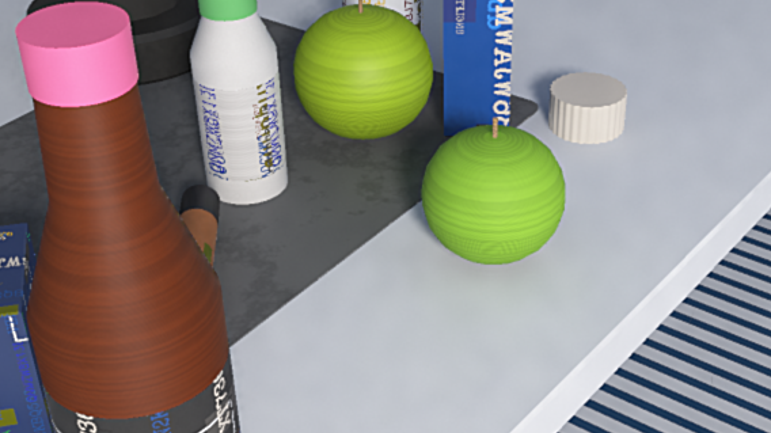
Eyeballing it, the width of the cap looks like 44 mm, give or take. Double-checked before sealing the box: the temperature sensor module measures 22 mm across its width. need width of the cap 45 mm
